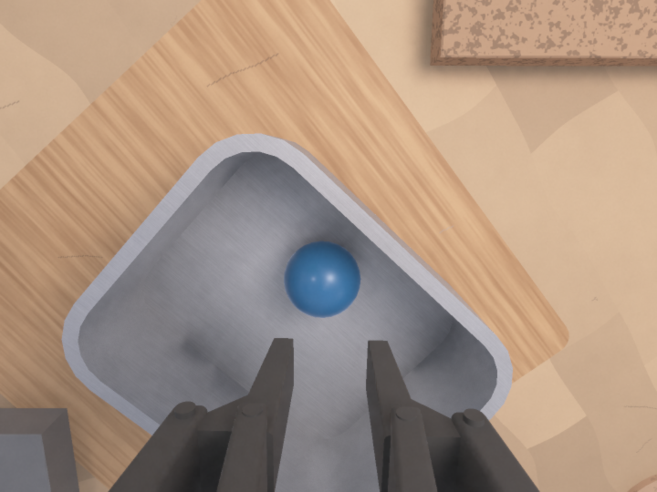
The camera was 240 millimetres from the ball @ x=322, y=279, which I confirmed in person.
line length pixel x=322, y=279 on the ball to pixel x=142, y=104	162 millimetres
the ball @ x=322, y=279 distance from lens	240 millimetres
